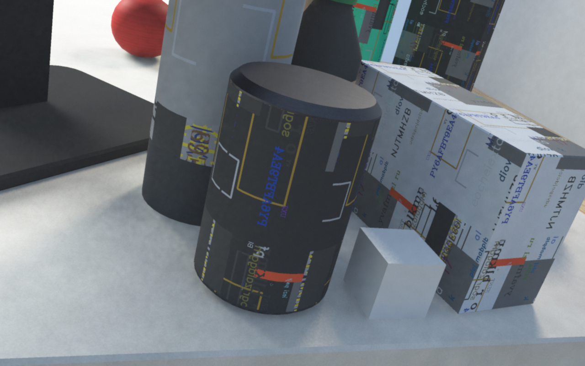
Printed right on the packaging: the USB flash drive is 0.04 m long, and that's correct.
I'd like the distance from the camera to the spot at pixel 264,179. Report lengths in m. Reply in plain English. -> It's roughly 0.254 m from the lens.
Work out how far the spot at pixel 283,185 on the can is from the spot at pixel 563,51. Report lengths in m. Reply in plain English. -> About 4.869 m apart.
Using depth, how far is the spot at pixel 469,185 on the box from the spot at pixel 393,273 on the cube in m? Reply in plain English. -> Straight line: 0.07 m.
